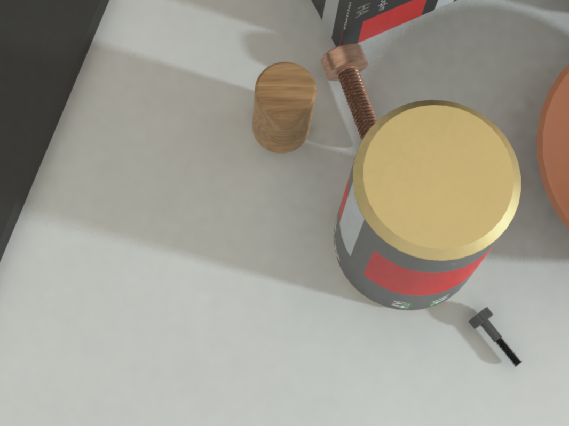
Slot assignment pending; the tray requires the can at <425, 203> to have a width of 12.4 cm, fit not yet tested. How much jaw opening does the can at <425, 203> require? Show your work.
Depth ≈ 60.3 cm
Opposite edges: (354, 159), (490, 249)
Span in the image = √((490 - 354)² + (249 - 159)²) = 163 px
Focal length ≈ 1380 px
Physical span = depth · span in the image / focal length = 60.3 · 163 / 1380 = 7.1 cm
